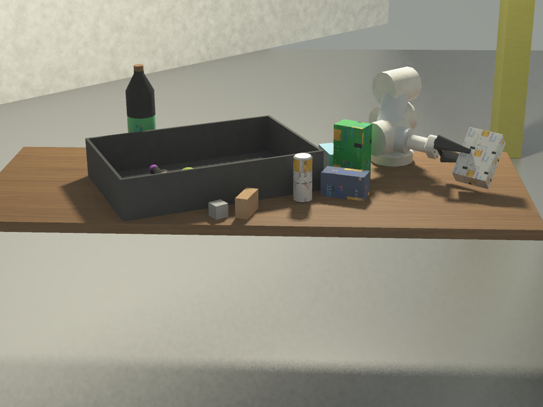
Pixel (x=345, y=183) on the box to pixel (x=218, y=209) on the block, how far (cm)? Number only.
38
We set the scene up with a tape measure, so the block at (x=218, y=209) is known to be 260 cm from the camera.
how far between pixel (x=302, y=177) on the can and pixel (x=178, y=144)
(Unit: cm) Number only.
50
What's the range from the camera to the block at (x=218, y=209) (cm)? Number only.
260
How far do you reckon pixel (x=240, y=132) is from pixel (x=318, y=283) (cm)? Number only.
79
